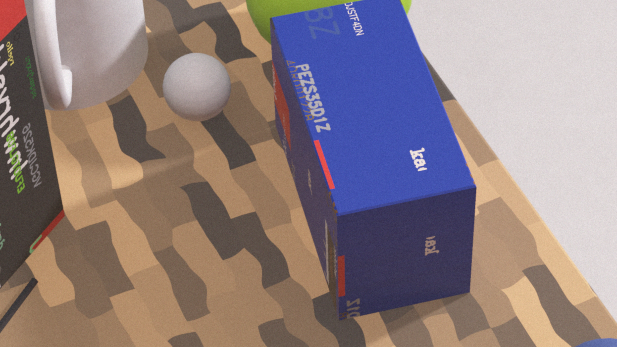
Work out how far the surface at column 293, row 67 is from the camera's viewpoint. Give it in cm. 84 cm
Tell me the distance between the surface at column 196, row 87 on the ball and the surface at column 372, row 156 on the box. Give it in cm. 13 cm
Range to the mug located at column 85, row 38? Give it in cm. 90 cm
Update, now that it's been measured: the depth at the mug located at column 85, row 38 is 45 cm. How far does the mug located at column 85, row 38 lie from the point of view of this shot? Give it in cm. 45 cm
